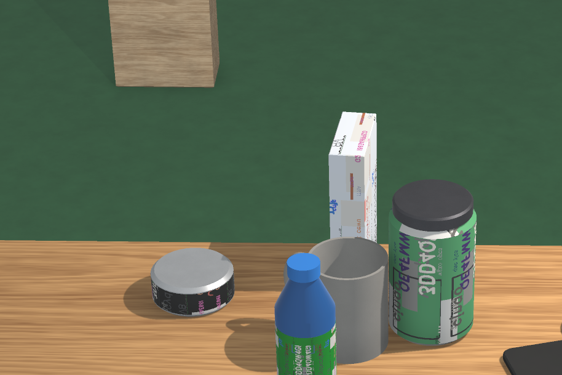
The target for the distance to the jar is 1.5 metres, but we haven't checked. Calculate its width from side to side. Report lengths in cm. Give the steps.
Distance ≈ 167.6 cm
Edges: (388, 262), (474, 262)
Size in the image = 474 - 388 = 86 px
Focal length ≈ 1710 px
Real size = distance * size in the image / focal length = 167.6 * 86 / 1710 = 8.4 cm
